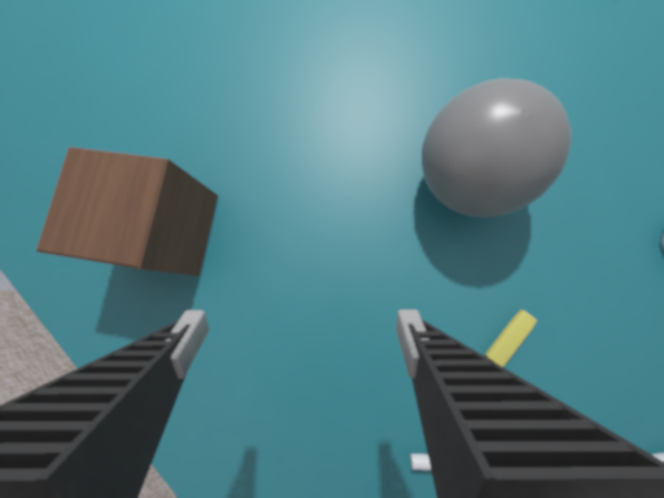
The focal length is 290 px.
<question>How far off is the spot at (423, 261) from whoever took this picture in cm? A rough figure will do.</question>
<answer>18</answer>
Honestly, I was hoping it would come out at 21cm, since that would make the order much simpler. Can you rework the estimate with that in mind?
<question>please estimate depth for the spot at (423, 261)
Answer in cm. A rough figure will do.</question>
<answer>18</answer>
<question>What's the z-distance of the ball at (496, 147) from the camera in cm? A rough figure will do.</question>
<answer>12</answer>
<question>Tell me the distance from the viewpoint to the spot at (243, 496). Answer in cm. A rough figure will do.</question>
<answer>17</answer>
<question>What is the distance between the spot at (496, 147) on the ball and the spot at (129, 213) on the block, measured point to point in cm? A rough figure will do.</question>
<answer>17</answer>
